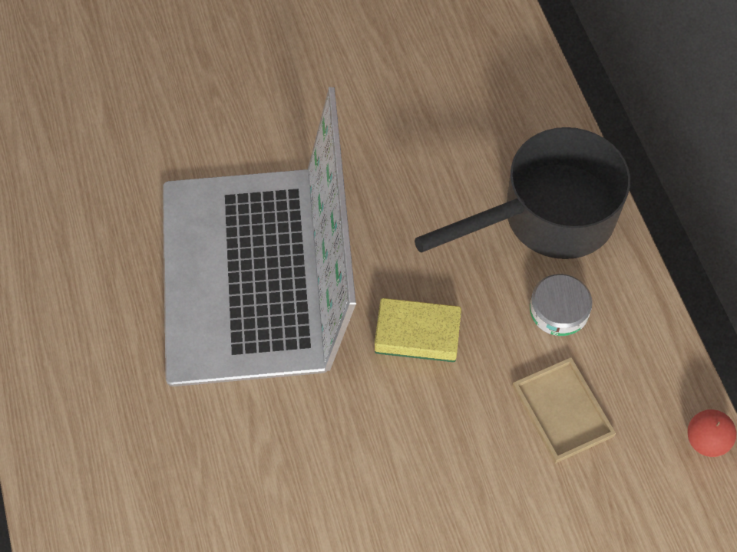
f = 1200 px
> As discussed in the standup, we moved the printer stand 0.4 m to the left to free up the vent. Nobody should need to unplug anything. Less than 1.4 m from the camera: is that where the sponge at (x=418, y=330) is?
No.
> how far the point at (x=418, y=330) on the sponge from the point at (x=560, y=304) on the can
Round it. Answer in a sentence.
They're about 0.2 m apart.
